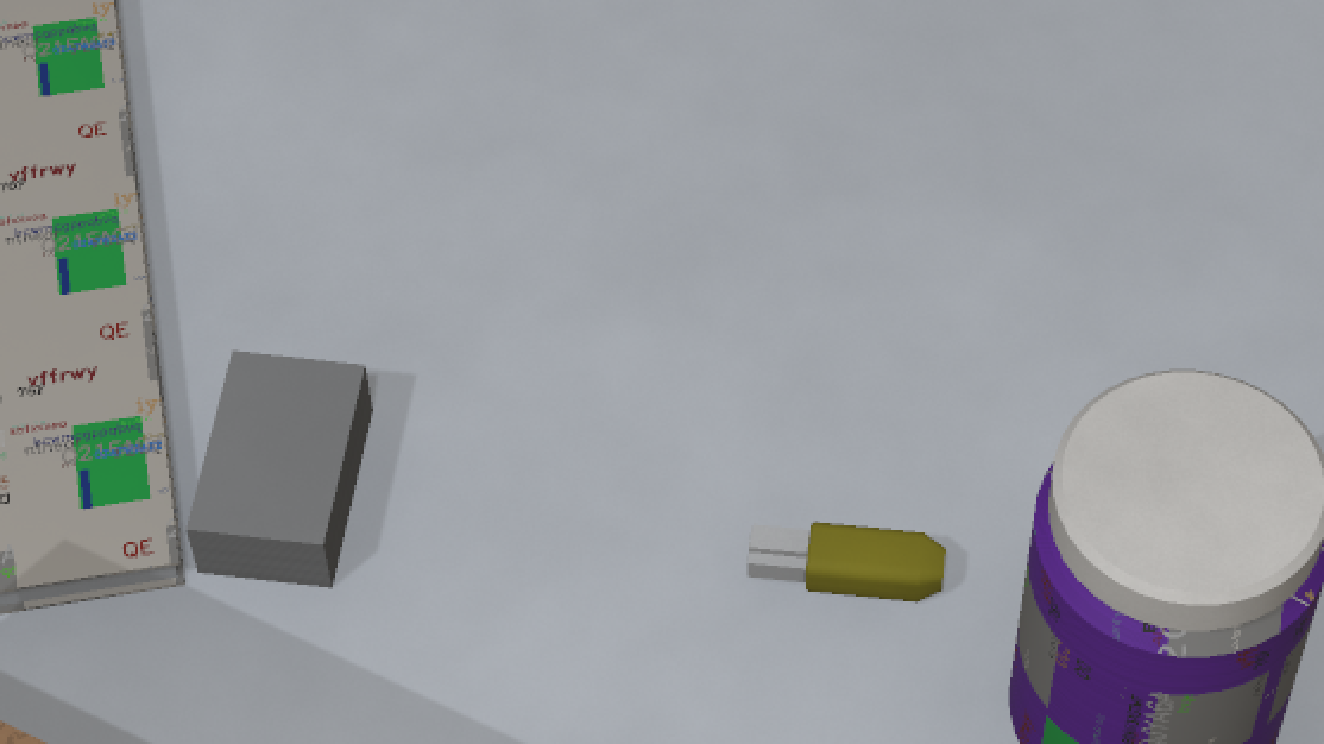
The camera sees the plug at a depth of 82.4cm.
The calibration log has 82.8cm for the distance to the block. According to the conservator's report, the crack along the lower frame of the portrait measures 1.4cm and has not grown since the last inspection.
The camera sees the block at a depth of 82.8cm.
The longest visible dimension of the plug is 4.8cm.
